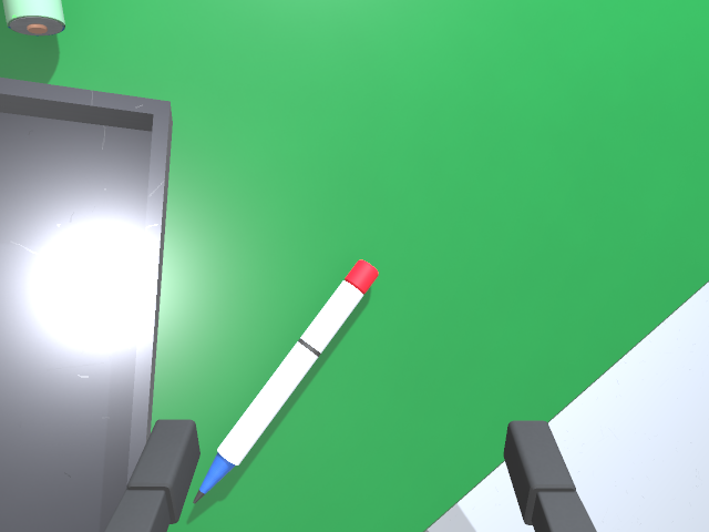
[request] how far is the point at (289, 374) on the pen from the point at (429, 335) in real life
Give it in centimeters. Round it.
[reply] In the real scene, the point at (289, 374) on the pen and the point at (429, 335) are separated by 7 centimeters, point to point.
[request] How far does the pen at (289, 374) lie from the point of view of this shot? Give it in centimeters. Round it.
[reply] Along the camera's viewing axis, the pen at (289, 374) is 23 centimeters out.
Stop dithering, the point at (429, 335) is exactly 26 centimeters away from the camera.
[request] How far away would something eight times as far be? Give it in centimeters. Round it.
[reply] That would be 208 centimeters.
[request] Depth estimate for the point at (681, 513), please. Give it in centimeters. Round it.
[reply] The distance between the lens and the point at (681, 513) is 120 centimeters.
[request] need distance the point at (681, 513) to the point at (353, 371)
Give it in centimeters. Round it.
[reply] The distance from the point at (681, 513) to the point at (353, 371) is 127 centimeters.
